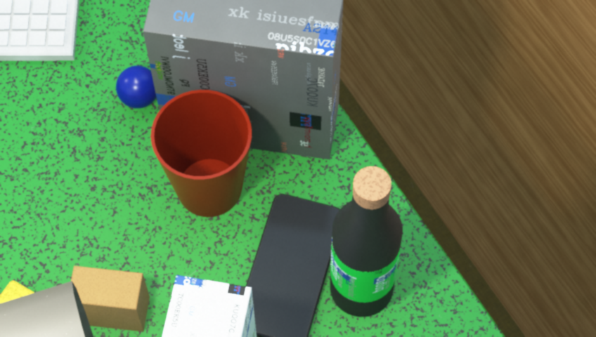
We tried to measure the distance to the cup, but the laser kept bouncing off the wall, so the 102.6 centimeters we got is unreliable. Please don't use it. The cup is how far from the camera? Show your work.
True span ≈ 8.7 cm
Edges: (165, 173), (251, 127)
Apparent span = √((251 − 165)² + (173 − 127)²) = 98 px
Focal length ≈ 1360 px
Distance = focal length × true span / apparent span = 1360 × 8.7 / 98 = 120.7 cm
